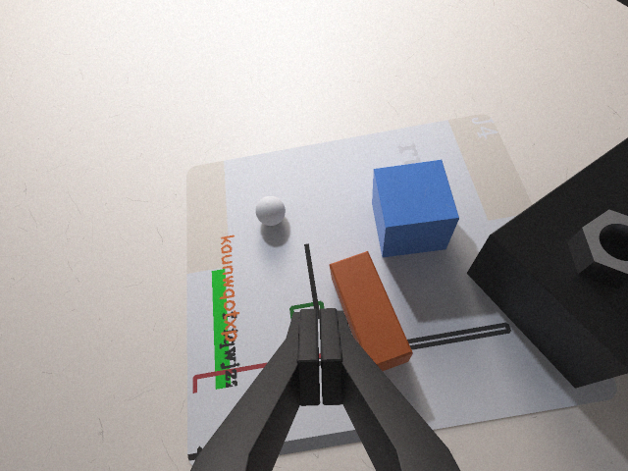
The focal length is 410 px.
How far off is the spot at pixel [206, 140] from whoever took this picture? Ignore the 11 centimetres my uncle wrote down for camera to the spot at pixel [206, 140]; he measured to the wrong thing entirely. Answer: roughly 43.2 centimetres
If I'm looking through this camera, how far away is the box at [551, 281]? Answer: roughly 25.8 centimetres
